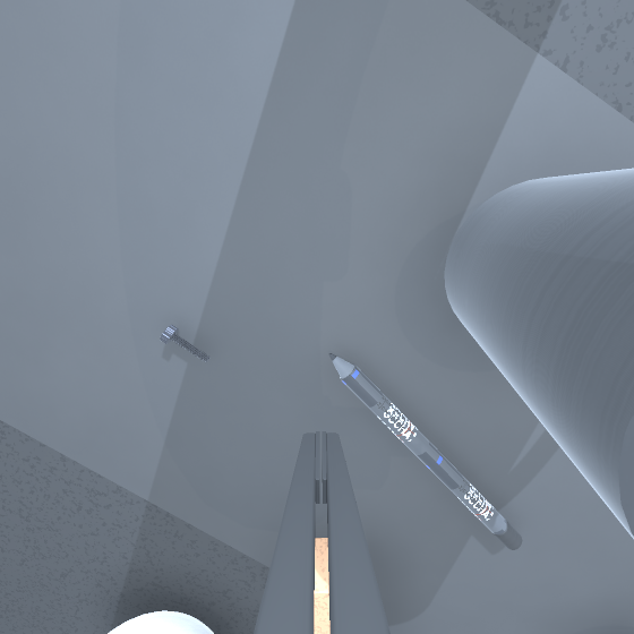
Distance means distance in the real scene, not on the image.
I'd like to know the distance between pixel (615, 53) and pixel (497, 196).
That's roughly 5.7 cm.
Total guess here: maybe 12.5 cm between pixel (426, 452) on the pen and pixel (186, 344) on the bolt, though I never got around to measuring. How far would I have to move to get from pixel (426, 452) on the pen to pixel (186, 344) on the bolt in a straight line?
Around 13.1 cm, point to point.
